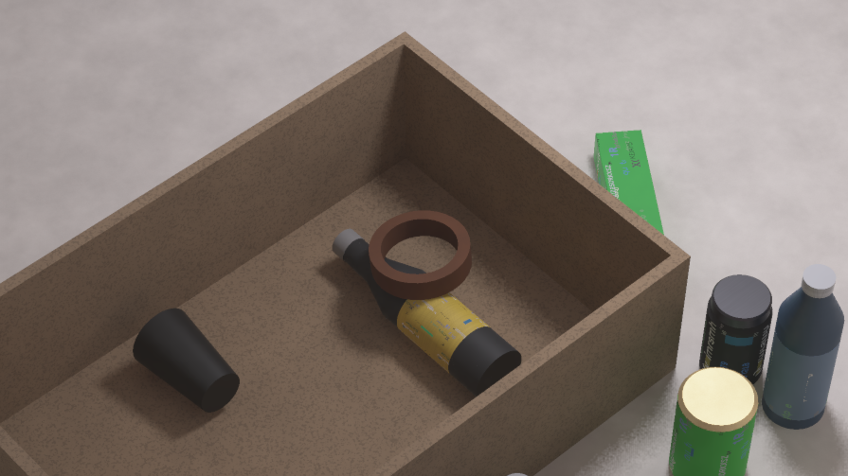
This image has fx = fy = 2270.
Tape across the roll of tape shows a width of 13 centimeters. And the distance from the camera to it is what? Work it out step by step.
True size = 13.0 cm (as stated)
Edges: (369, 261), (470, 249)
Size in pixels = √((470 − 369)² + (261 − 249)²) = 102 px
Depth = focal length × true size ÷ size in pixels = 2270 × 13.0 ÷ 102 = 289.3 cm
